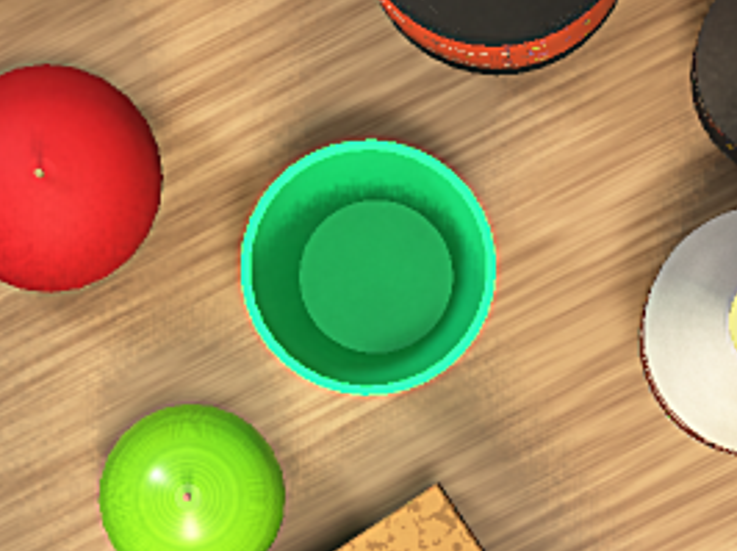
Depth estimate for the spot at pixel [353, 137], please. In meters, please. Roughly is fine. 2.4
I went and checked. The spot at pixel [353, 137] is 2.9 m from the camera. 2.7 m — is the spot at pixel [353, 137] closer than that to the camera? No.
